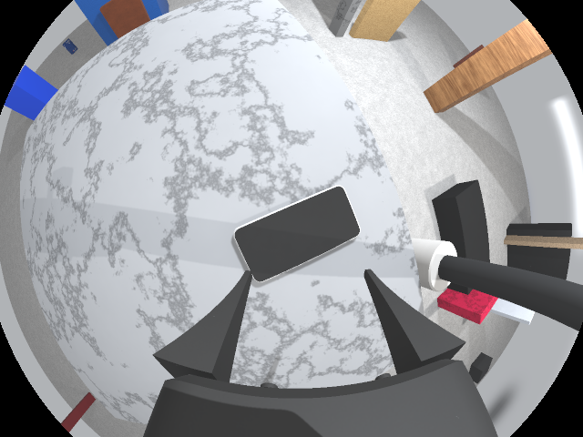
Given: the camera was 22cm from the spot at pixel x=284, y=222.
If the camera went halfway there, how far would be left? Going by the figure you gave, it's 11cm.
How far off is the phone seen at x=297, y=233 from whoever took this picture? 22.2cm.
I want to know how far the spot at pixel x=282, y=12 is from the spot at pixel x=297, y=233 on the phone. I get 44.9cm.
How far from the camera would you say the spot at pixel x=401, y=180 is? The camera is 98.4cm from the spot at pixel x=401, y=180.
